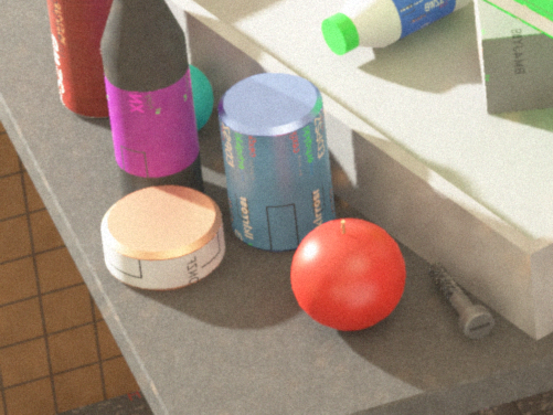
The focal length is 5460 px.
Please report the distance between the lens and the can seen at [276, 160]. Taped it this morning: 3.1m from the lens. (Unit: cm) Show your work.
Distance ≈ 310.0 cm, as given
There's nothing to calculate: the depth is 310.0 cm.
